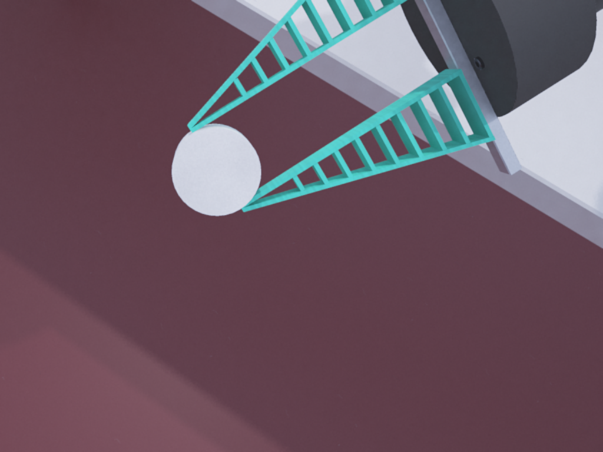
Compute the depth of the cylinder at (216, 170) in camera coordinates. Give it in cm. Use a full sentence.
The z-distance from the camera to the cylinder at (216, 170) is 22.8 centimeters.
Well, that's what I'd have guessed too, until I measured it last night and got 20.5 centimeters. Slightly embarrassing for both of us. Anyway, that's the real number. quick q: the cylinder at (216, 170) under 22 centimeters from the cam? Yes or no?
Yes.
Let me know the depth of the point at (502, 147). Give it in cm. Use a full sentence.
The range from the camera to the point at (502, 147) is 22.5 centimeters.
